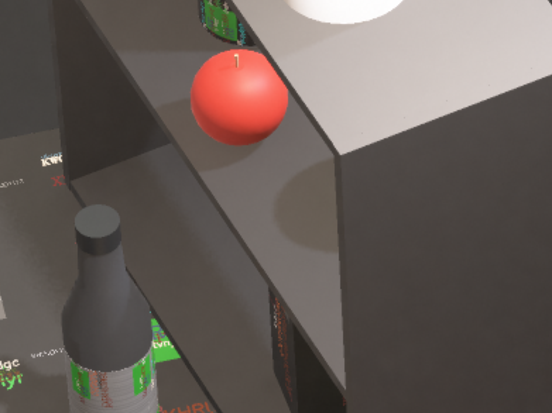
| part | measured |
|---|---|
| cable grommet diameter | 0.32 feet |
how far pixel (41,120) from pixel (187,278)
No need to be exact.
4 feet
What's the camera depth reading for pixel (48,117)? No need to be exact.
18 feet
